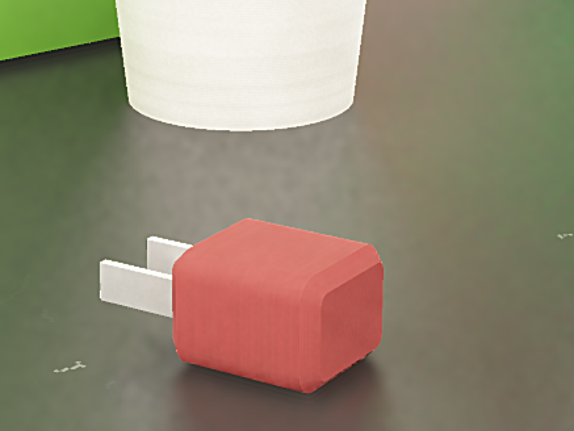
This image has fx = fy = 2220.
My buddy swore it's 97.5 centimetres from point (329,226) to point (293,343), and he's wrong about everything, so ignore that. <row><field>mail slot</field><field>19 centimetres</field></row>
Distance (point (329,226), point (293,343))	7.7 centimetres.
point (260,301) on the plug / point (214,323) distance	1 centimetre.
